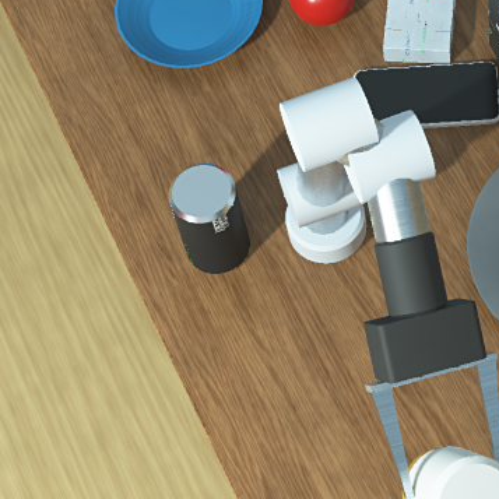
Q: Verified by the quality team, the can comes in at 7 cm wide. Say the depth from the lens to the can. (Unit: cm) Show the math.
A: Real size: about 7.0 cm (your figure)
Edge pixels: (179, 228), (240, 208)
Size in the image = sqrt((240 - 179)^2 + (228 - 208)^2) = 64 px
Focal length: about 1960 px
Distance = focal length * real size / size in the image = 1960 * 7.0 / 64 = 214.4 cm
